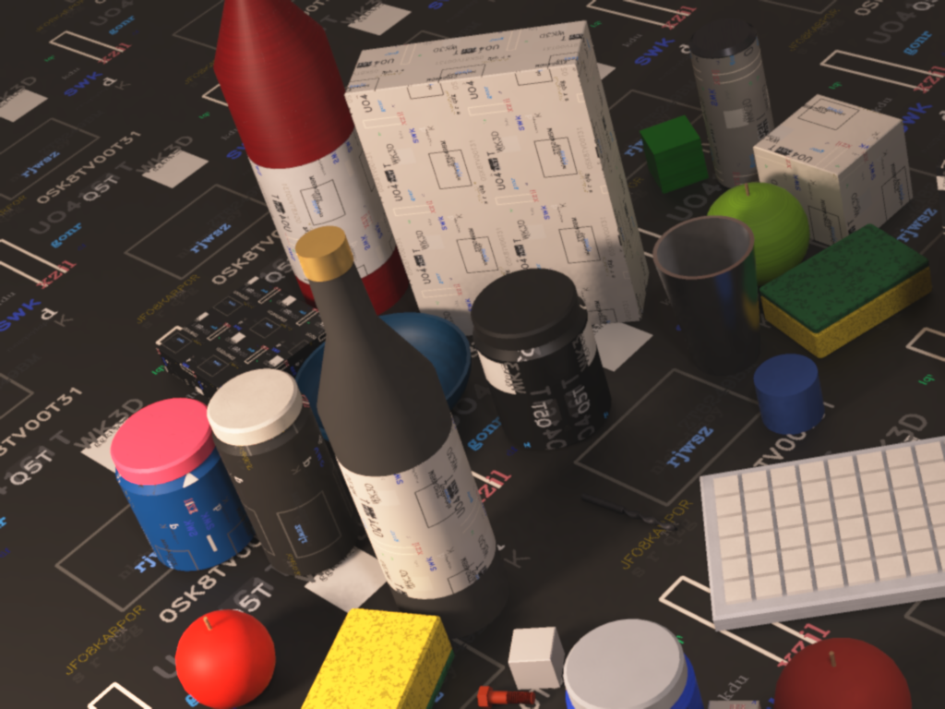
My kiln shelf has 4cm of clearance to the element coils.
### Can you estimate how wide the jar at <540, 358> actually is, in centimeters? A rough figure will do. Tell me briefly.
The span of the jar at <540, 358> from edge to edge is 8cm.

